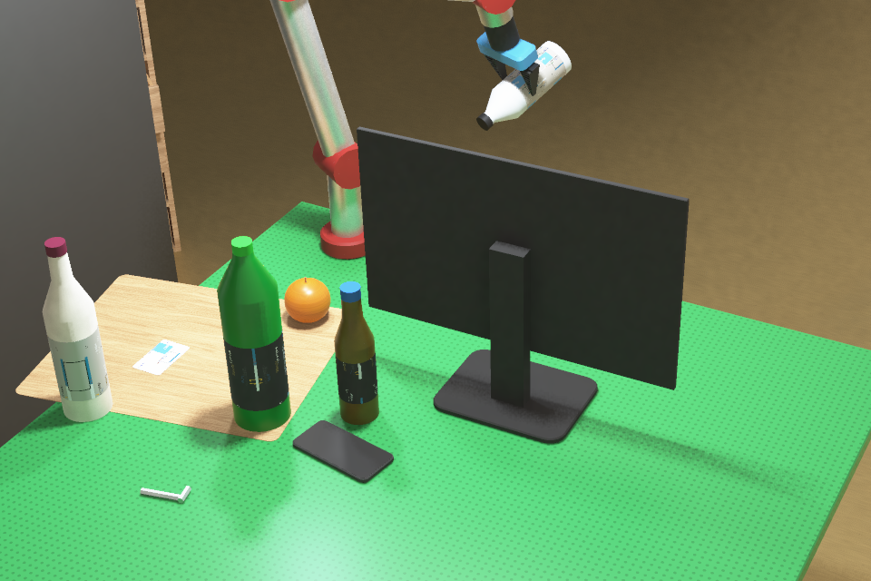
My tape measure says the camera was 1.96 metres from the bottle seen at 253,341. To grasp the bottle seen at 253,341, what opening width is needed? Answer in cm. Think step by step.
Depth = 196.0 cm (as stated)
Endpoints: (223, 337), (281, 330)
Size in pixels = sqrt((281 - 223)^2 + (337 - 330)^2) = 58 px
Focal length: about 1490 px
True size = depth * size in pixels / focal length = 196.0 * 58 / 1490 = 7.6 cm
